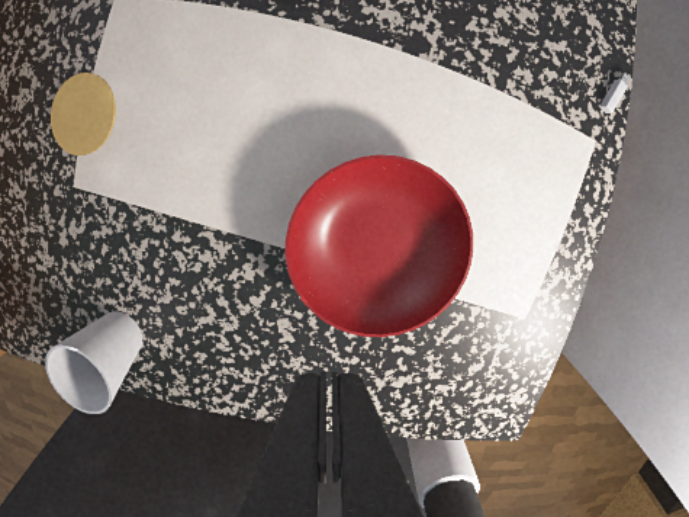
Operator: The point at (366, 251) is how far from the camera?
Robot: 37 centimetres
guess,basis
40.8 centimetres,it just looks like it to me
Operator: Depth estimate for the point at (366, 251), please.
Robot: 37 centimetres
